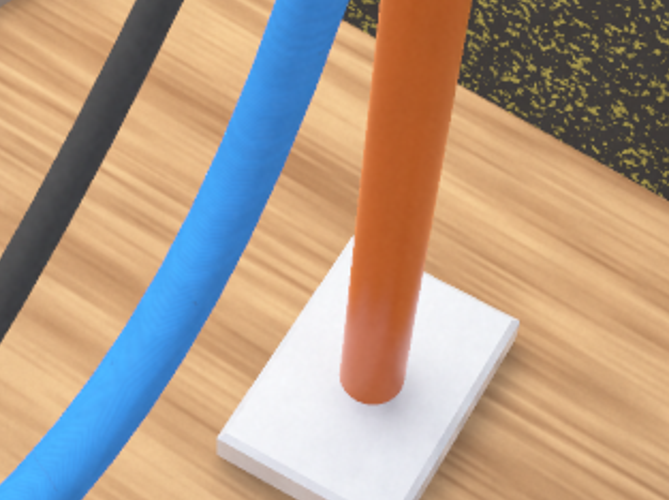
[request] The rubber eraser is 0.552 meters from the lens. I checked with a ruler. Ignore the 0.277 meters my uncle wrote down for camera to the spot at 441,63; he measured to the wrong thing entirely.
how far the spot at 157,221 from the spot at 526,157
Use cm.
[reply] ~11.7cm
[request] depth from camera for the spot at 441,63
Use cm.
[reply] ~38.3cm
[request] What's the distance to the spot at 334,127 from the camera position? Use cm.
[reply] ~58.4cm
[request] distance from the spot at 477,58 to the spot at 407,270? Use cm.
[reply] ~46cm
